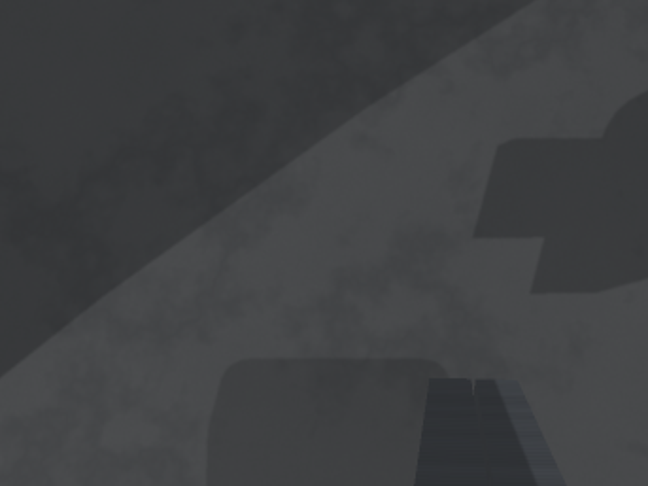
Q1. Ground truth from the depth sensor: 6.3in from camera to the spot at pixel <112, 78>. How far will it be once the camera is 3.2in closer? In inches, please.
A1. 3.1in.

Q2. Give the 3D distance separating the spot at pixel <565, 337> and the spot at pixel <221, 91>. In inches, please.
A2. Roughly 4.4in.

